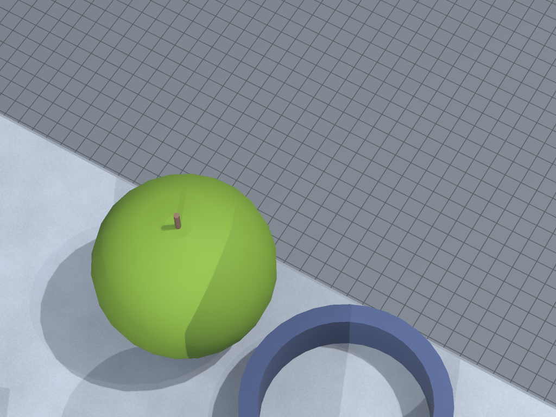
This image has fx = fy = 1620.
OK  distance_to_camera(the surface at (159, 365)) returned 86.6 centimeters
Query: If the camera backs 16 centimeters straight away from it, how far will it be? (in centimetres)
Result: 102.6
